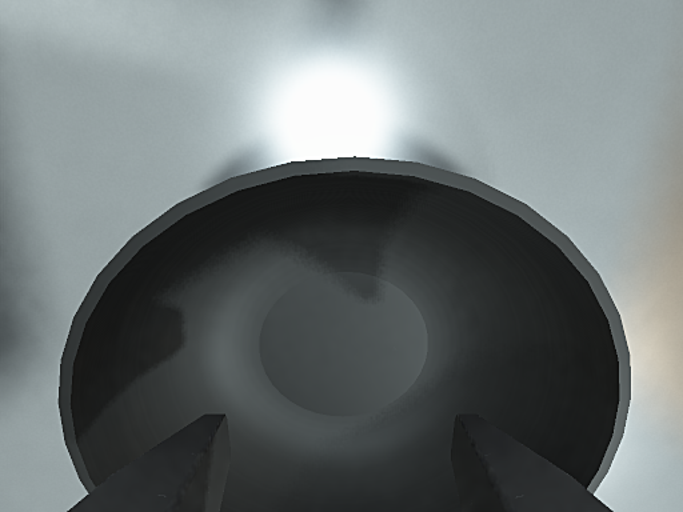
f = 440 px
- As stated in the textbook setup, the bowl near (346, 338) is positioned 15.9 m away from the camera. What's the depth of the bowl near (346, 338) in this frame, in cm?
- That 15.9 m doesn't fit this picture. I'd estimate 15.9 centimeters.
